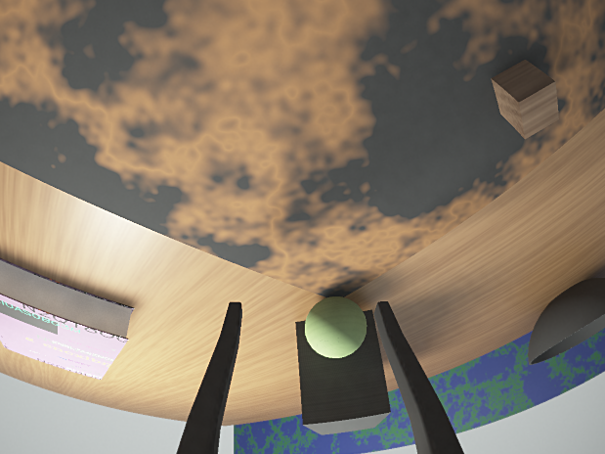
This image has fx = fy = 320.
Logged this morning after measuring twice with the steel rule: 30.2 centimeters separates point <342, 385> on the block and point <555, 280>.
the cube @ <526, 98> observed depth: 10.5 centimeters
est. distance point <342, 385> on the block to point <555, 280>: 30.2 centimeters
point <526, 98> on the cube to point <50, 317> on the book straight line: 34.2 centimeters
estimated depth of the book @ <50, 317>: 19.8 centimeters
